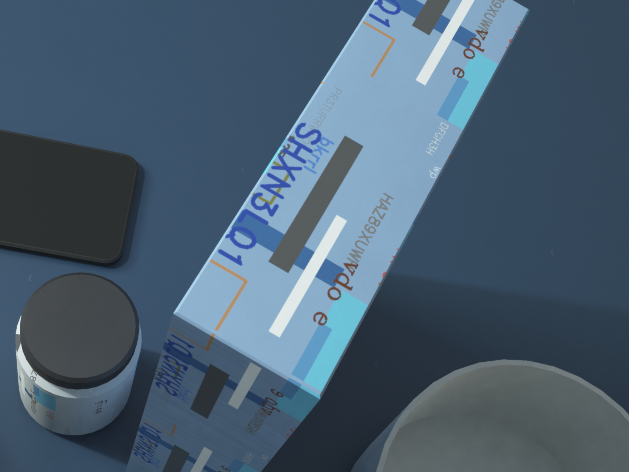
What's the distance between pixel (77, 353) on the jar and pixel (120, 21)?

0.289 metres.

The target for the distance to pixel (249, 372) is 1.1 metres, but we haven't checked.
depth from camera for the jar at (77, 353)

0.536 metres.

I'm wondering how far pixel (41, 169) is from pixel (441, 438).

0.297 metres.

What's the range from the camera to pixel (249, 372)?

0.348 metres.

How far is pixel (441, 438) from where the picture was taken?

0.665 metres.

